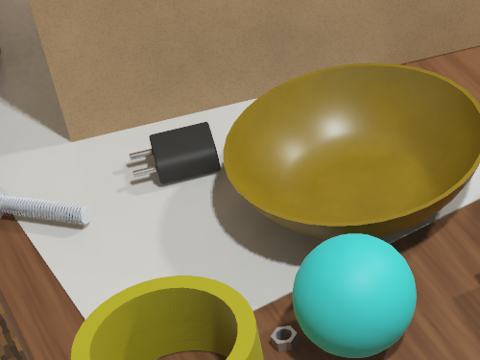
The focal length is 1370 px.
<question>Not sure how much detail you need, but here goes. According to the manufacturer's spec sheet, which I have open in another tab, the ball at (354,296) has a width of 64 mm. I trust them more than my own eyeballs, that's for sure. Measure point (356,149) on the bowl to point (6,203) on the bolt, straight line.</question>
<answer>223 mm.</answer>
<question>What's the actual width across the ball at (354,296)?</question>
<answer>64 mm.</answer>
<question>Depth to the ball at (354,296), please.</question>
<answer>706 mm.</answer>
